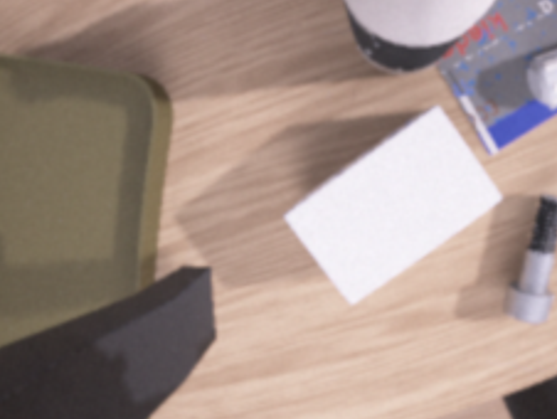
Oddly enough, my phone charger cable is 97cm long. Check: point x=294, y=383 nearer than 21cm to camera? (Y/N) N
